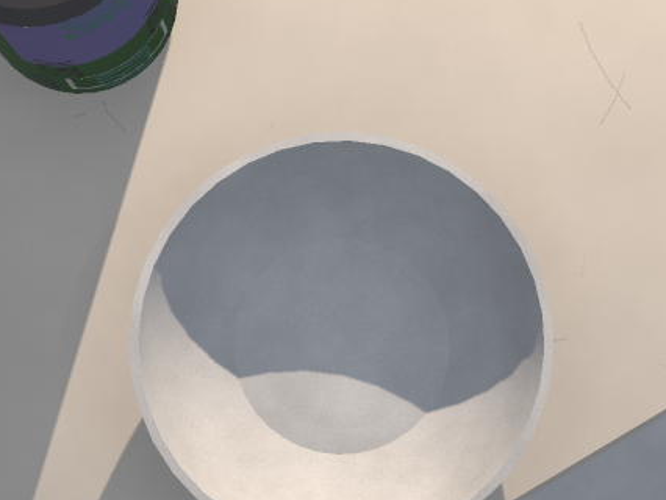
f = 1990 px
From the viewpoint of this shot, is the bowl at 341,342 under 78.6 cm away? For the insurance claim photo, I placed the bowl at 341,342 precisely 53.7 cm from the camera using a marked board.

yep

